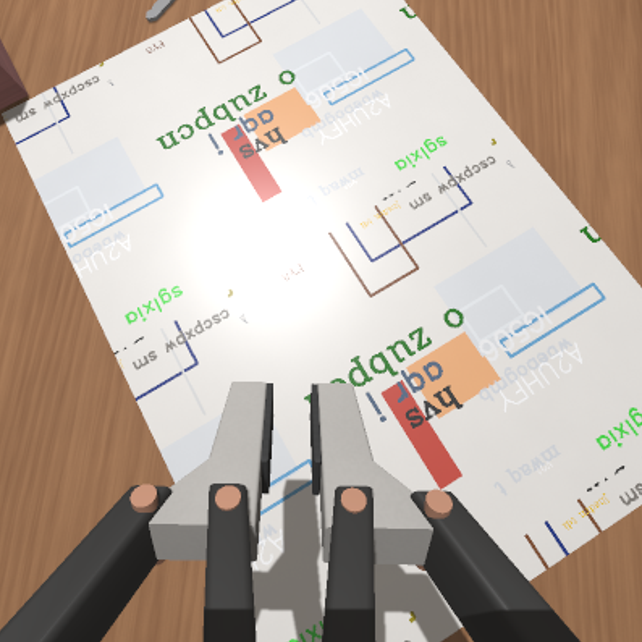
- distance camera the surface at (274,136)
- 21.7 centimetres, roughly.
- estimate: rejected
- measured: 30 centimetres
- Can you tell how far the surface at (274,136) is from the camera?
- Depth: 30 centimetres.
